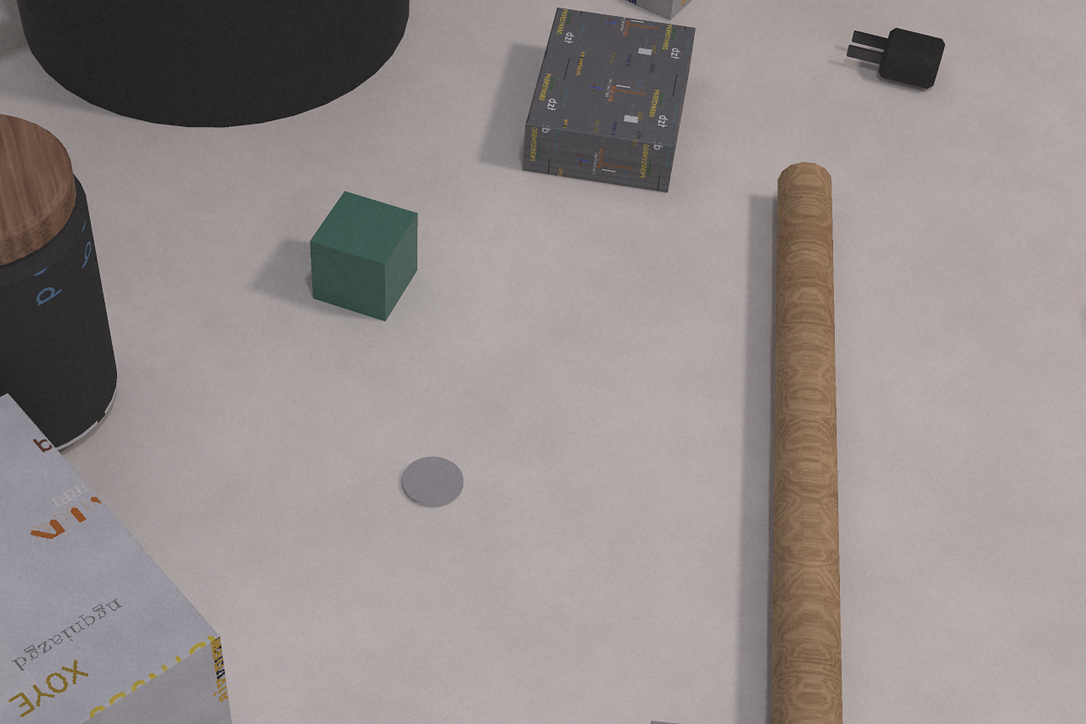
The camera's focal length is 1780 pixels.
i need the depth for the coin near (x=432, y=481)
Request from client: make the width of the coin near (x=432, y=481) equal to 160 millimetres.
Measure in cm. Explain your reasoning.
Actual size ≈ 2.4 cm
Edges: (401, 485), (462, 478)
Size in the image = √((462 − 401)² + (485 − 478)²) = 61 px
Distance = focal length × actual size / size in the image = 1780 × 2.4 / 61 = 70.0 cm
